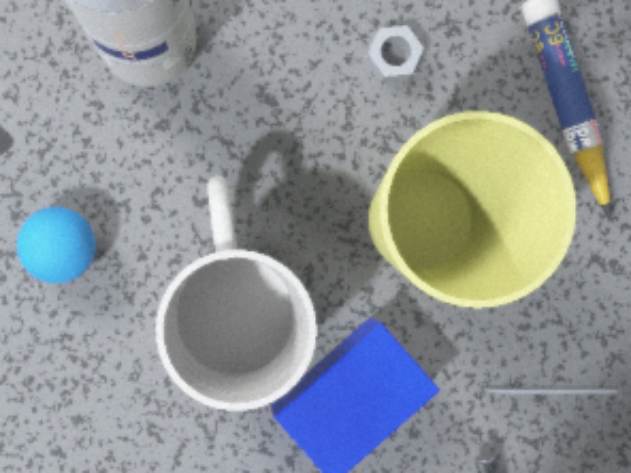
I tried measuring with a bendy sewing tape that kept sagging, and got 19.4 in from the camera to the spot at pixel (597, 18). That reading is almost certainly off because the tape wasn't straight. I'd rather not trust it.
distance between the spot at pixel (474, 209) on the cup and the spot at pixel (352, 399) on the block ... 4.8 in
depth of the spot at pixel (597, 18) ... 17.4 in
